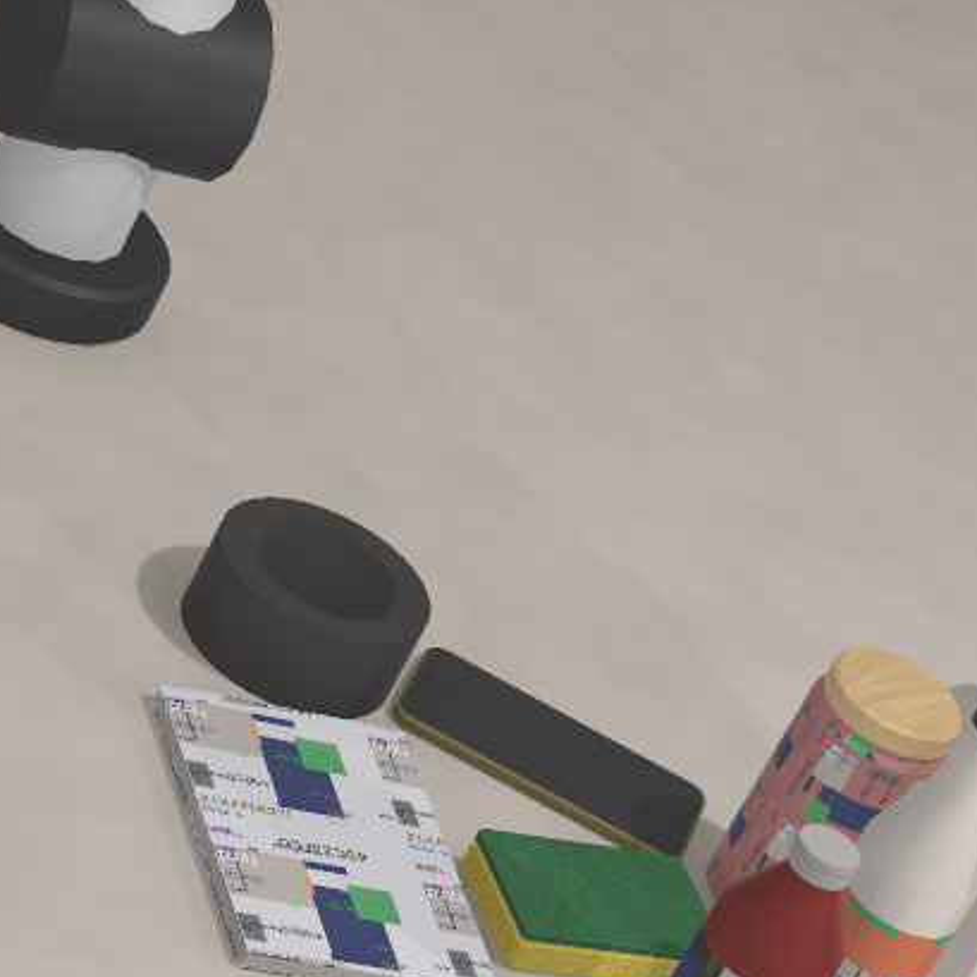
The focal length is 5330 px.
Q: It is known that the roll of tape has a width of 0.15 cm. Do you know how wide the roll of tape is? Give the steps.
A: 0.15 cm can't be right, so I'll go by the picture.
Depth ≈ 254.6 cm
Edge pixels: (203, 557), (408, 660)
Span in the image = √((408 - 203)² + (660 - 557)²) = 229 px
True span = depth · span in the image / focal length = 254.6 · 229 / 5330 = 10.9 cm
